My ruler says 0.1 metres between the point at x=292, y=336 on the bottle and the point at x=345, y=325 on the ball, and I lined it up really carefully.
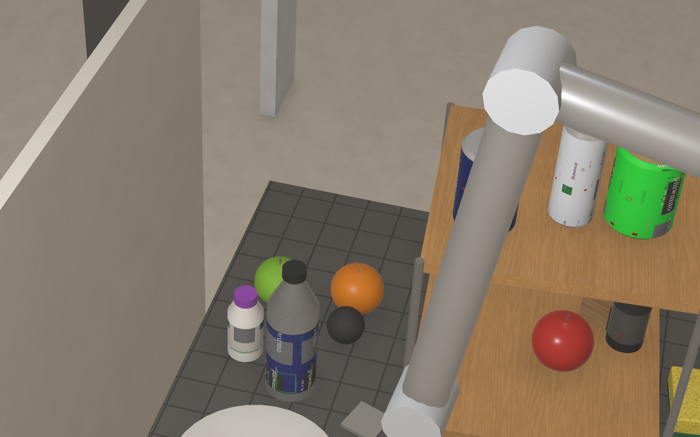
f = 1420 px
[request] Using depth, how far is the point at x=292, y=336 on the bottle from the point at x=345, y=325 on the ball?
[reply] 0.1 metres
